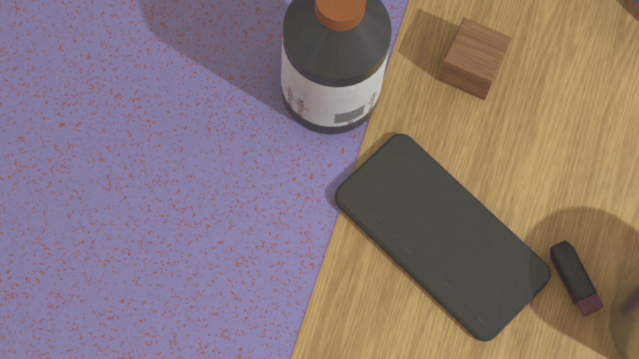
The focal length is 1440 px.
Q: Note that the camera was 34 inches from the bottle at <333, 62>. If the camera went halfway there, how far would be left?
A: 17 inches.
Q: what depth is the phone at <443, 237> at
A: 37 inches.
